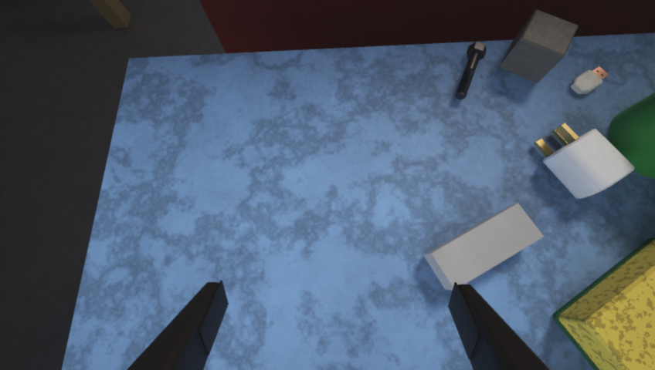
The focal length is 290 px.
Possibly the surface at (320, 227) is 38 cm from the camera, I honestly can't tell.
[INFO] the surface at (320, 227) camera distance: 25.9 cm.
